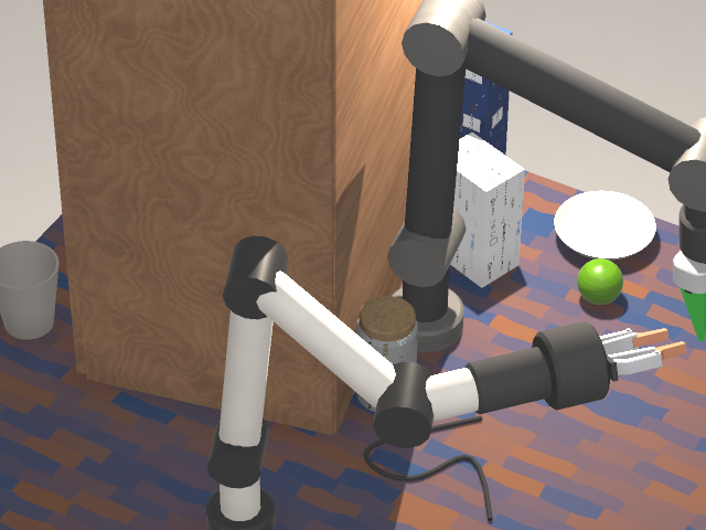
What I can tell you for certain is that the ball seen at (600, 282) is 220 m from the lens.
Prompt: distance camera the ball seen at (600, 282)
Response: It looks closer to 3.35 m, so I'd double-check that 220 m.

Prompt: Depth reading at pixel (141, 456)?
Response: Roughly 3.2 m.

